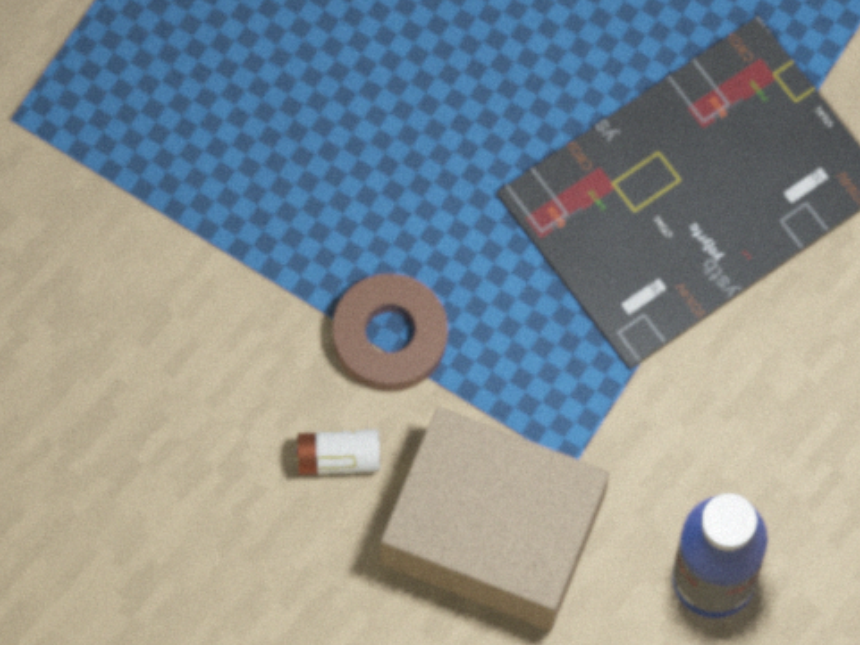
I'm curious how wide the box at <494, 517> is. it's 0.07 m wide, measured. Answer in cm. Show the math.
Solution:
Real span = 7.0 cm (your figure)
So the width is 7.0 cm.
